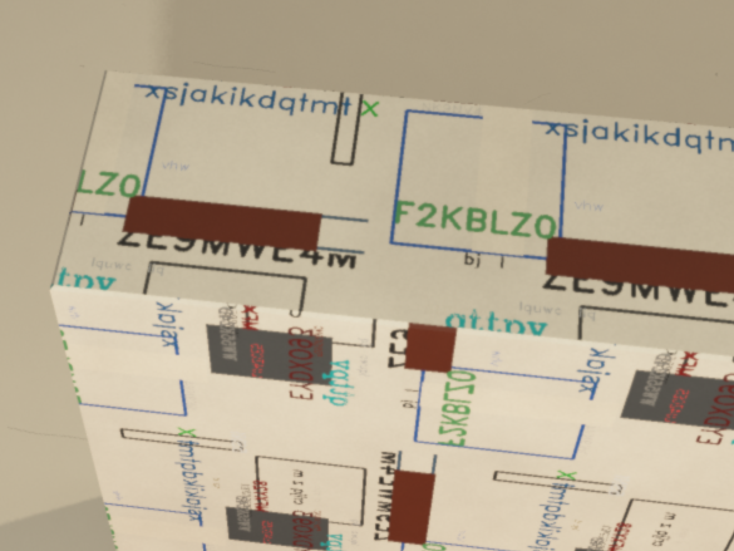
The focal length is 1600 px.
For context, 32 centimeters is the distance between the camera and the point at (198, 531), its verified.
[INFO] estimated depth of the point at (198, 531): 32 centimeters
